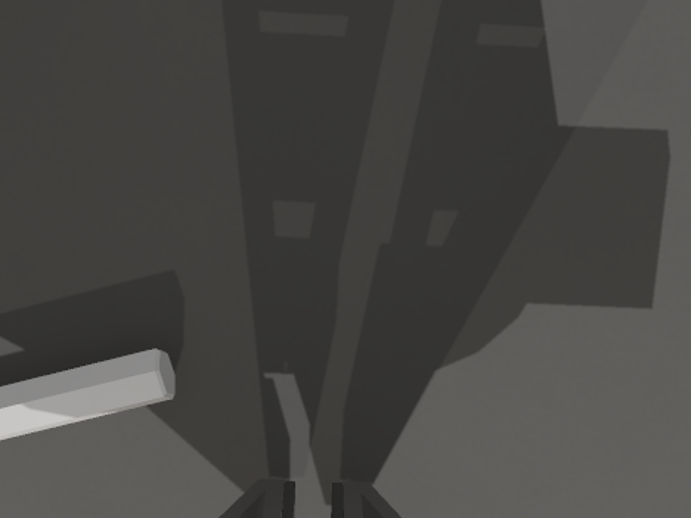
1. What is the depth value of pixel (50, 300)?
4.6 inches.
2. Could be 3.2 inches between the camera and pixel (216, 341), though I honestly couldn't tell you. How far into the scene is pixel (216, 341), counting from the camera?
4.7 inches.
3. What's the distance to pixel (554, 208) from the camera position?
4.5 inches.
